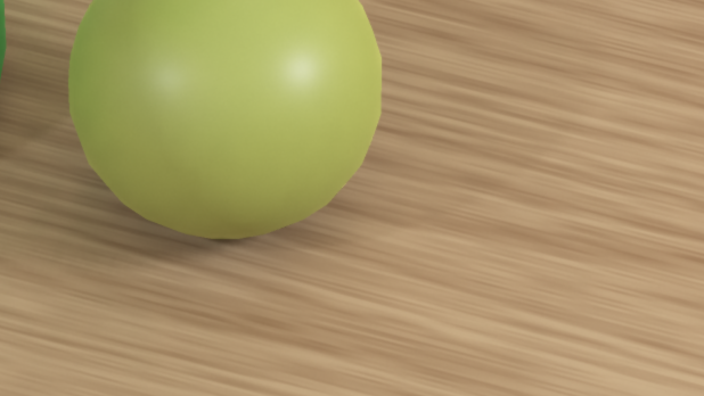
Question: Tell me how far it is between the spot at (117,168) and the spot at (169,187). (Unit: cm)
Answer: Roughly 1.2 centimeters.

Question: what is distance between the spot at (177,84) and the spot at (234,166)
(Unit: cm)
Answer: Roughly 1.9 centimeters.

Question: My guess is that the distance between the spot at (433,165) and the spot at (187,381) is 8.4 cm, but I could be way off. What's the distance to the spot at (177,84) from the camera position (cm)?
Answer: Roughly 114 centimeters.

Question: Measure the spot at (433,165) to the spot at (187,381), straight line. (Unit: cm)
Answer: Roughly 8 centimeters.

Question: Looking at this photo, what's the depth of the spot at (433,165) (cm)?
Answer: Roughly 119.4 centimeters.

